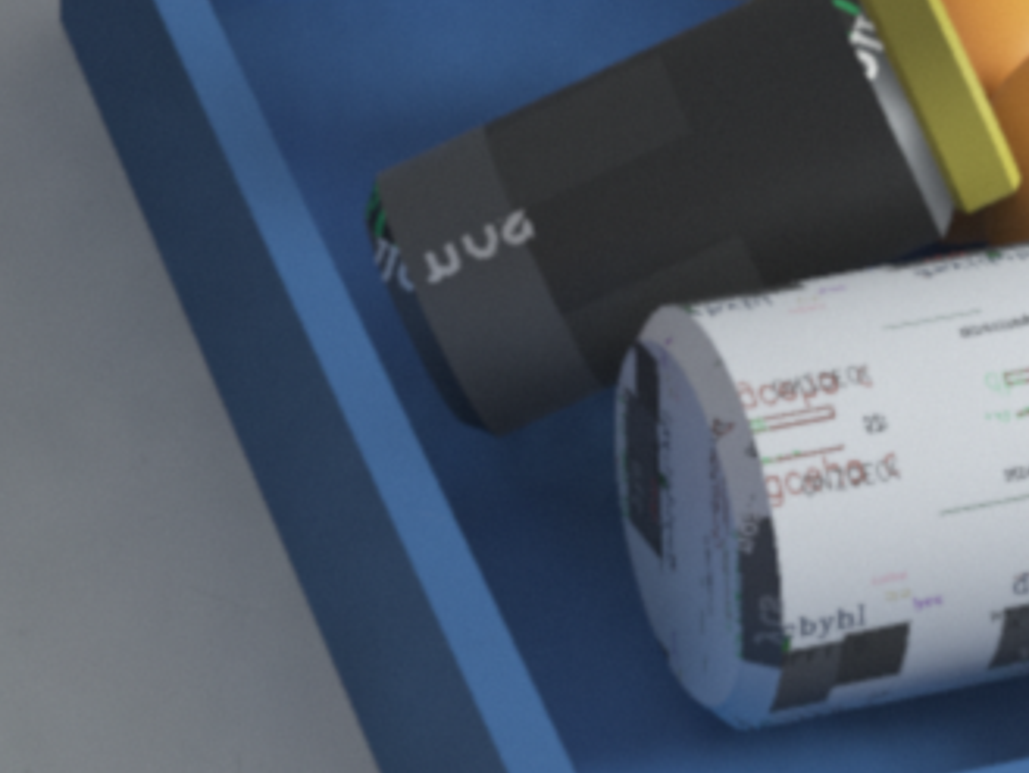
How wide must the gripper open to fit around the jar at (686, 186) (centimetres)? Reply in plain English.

It measures about 5.5 centimeters.

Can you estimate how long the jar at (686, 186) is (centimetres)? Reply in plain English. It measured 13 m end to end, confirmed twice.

That 13 m doesn't fit this picture. I'd estimate 13.1 centimeters.

